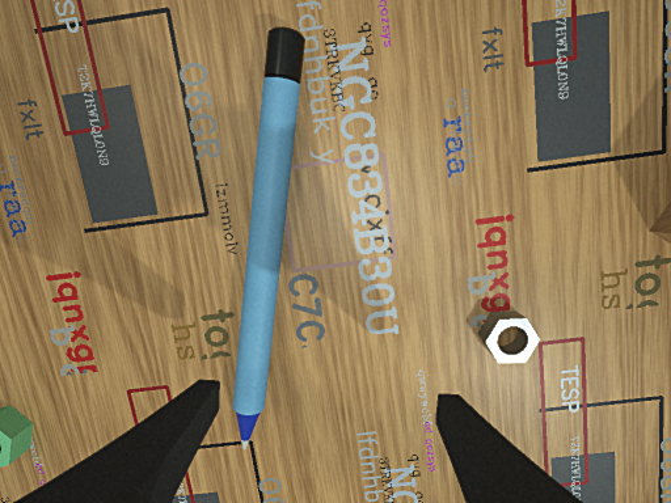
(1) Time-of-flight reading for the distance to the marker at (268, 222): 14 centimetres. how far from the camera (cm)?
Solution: 14 cm
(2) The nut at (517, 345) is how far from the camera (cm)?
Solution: Around 15.6 cm
